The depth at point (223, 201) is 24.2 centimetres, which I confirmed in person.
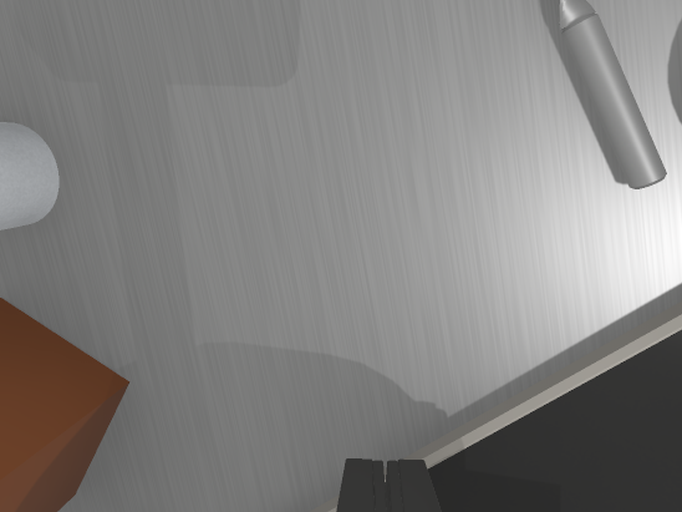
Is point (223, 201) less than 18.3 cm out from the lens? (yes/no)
no
